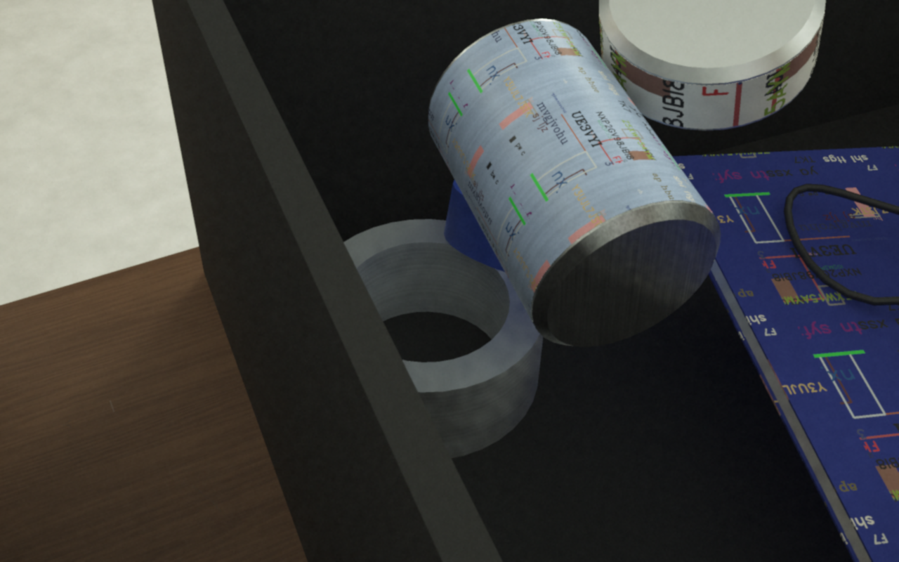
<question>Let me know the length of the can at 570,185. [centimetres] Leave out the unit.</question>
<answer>12.6</answer>
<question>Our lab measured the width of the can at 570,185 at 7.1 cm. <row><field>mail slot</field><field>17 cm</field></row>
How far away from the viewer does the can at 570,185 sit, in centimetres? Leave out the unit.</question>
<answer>37.6</answer>
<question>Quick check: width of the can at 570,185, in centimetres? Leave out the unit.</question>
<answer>7.1</answer>
